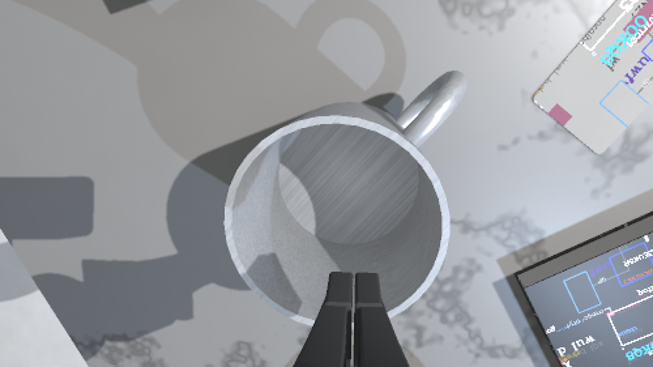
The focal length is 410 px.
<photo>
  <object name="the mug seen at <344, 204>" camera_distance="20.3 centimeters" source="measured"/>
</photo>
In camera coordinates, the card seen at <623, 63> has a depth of 17.4 centimeters.
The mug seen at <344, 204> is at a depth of 20.3 centimeters.
